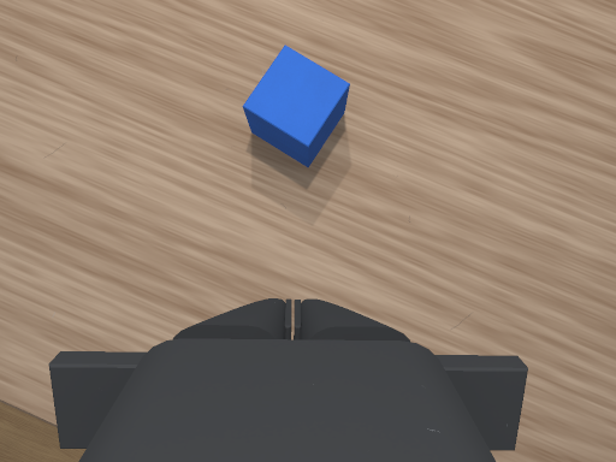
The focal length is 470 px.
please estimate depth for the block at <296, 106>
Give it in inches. 9.6 inches
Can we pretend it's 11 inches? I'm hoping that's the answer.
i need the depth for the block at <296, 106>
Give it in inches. 9.6 inches
